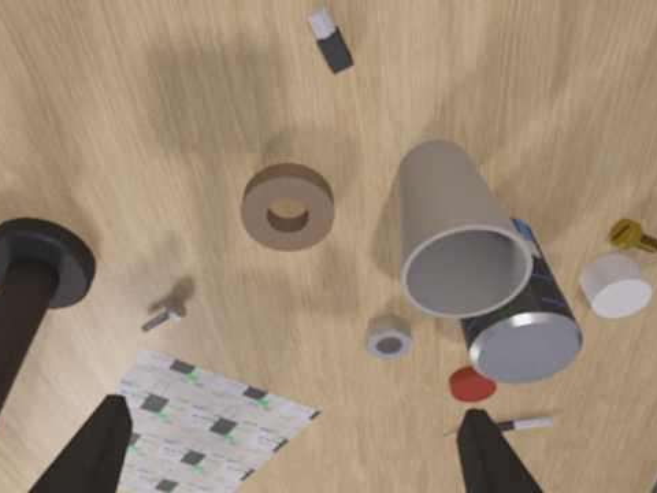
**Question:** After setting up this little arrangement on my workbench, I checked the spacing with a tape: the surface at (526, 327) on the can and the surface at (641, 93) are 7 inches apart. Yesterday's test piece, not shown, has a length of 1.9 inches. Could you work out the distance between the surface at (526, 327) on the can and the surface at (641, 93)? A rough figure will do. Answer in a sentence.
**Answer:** The straight-line distance between the surface at (526, 327) on the can and the surface at (641, 93) is 7 inches.

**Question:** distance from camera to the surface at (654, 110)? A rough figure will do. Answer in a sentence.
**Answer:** Measured from the camera, the surface at (654, 110) is 16 inches away.

